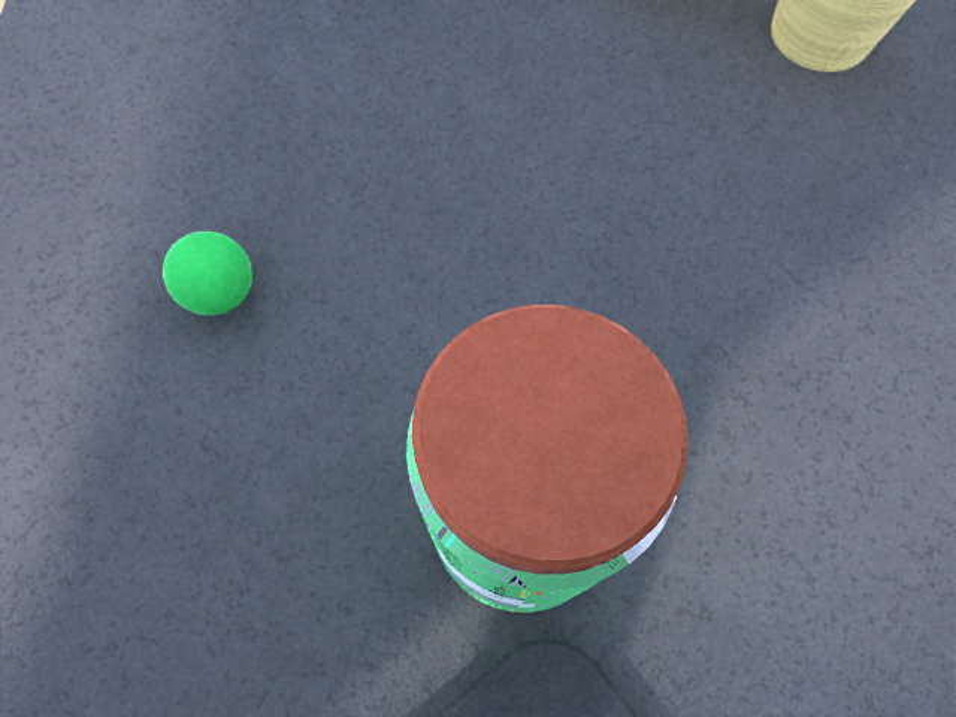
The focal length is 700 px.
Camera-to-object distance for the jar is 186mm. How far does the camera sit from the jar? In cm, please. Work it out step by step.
Distance = 18.6 cm (given)
No estimate is needed, so the answer is 18.6 cm.
